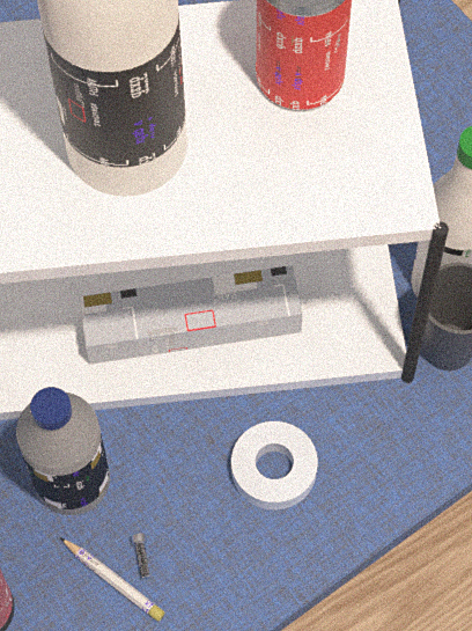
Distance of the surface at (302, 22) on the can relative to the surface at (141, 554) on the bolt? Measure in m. My estimate is 0.462m.
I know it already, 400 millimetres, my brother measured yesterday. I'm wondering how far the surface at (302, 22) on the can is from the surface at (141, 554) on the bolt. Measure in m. That's given as 0.4m.
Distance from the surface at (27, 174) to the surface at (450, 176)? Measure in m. 0.287m
